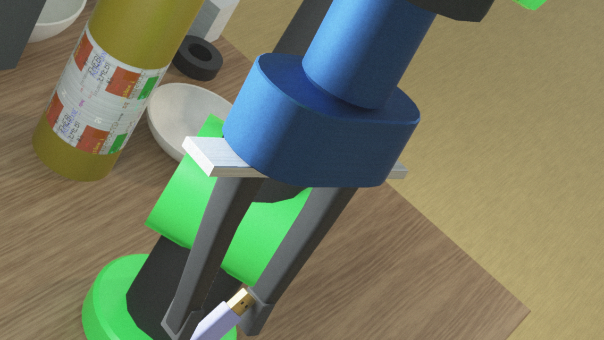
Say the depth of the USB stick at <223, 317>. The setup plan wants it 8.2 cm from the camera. 63.6 cm
